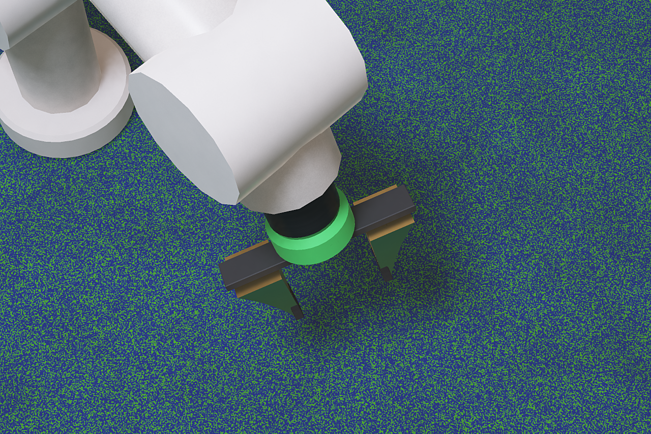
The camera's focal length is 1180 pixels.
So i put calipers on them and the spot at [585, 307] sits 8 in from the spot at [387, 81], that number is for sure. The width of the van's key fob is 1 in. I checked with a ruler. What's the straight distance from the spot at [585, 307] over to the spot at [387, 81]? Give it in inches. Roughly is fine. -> 8 in
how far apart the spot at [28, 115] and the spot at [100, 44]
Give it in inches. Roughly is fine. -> 3 in
